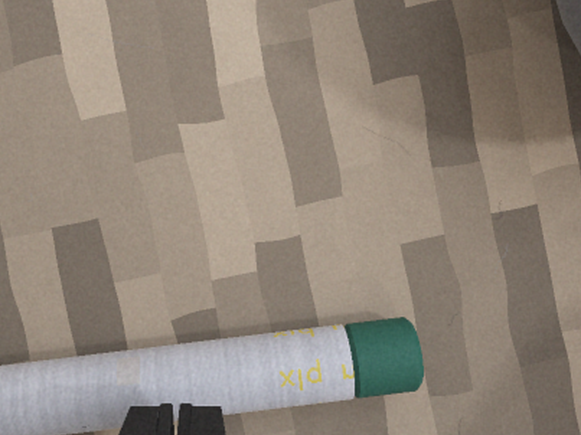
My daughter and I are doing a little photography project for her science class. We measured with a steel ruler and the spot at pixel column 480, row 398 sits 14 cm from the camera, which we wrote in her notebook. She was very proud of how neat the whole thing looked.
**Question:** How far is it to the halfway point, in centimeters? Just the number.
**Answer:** 7

